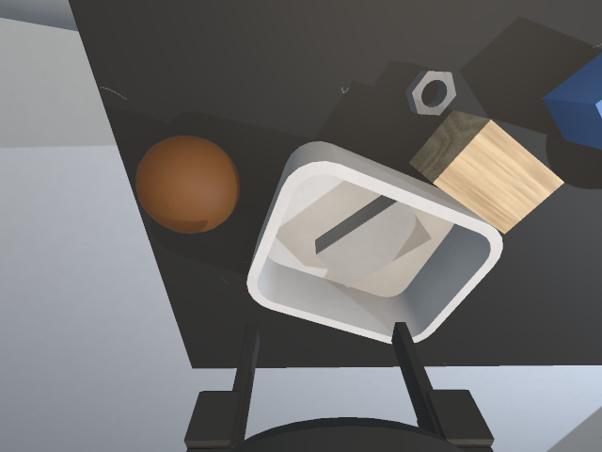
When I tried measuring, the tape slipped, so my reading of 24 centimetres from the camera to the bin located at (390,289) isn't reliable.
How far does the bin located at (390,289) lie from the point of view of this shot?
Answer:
27.9 centimetres
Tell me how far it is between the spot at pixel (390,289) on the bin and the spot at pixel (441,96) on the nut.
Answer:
17.6 centimetres
